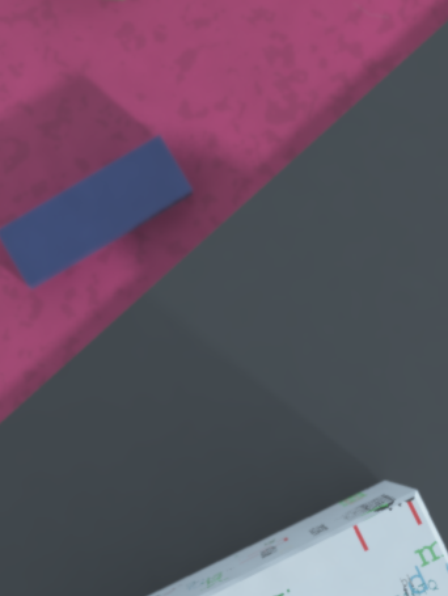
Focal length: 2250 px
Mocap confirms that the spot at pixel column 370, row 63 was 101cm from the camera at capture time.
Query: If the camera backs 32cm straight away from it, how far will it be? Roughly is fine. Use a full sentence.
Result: It works out to 133cm.
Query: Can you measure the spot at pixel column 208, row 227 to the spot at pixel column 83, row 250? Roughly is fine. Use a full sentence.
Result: The direct distance between the spot at pixel column 208, row 227 and the spot at pixel column 83, row 250 works out to 6cm.
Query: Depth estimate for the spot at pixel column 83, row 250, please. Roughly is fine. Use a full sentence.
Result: Measured from the camera, the spot at pixel column 83, row 250 is 98cm away.
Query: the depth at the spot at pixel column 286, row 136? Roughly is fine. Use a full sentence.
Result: The depth at the spot at pixel column 286, row 136 is 101cm.
